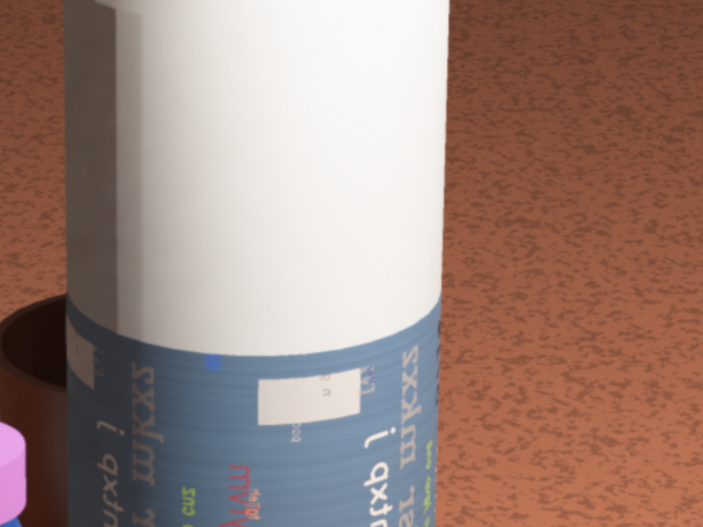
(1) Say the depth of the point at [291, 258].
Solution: About 82.6 centimetres.
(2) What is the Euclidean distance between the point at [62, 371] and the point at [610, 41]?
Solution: About 61.1 centimetres.
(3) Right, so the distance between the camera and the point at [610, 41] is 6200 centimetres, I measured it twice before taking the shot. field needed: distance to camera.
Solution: Roughly 156.4 centimetres. The 6200 centimetres figure must have the wrong number or unit.
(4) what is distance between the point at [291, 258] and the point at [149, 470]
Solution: About 6.3 centimetres.
